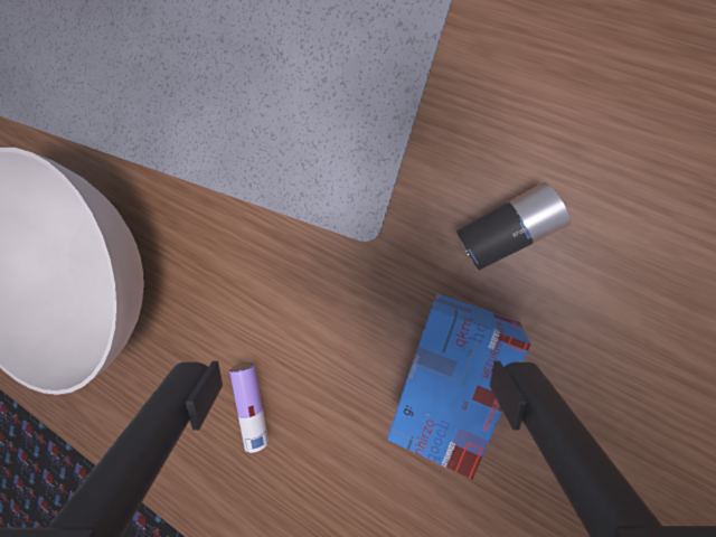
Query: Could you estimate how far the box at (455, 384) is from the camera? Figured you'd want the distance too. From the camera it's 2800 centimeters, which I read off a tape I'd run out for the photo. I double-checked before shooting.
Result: It looks closer to 17.9 centimeters, so I'd double-check that 2800 centimeters.
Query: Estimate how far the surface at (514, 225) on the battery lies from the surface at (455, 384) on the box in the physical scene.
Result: 8.8 centimeters
